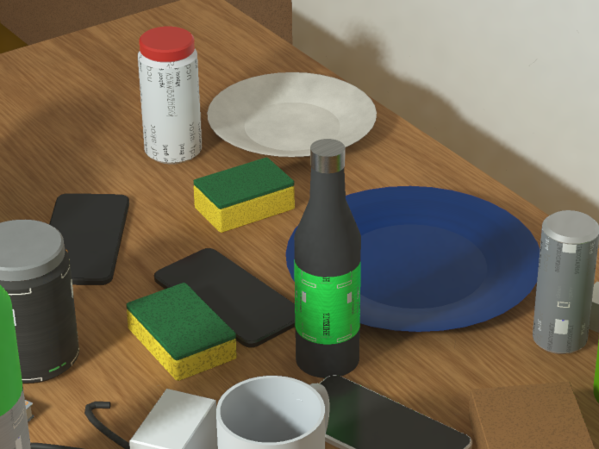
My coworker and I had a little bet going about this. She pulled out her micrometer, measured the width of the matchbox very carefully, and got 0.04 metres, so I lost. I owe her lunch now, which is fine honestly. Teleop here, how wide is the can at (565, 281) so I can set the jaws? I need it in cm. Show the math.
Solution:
Depth ≈ 157.8 cm
Endpoints: (538, 279), (593, 285)
Span in pixels = √((593 − 538)² + (285 − 279)²) = 55 px
Focal length ≈ 1700 px
Actual span = depth × span in pixels ÷ focal length = 157.8 × 55 ÷ 1700 = 5.1 cm
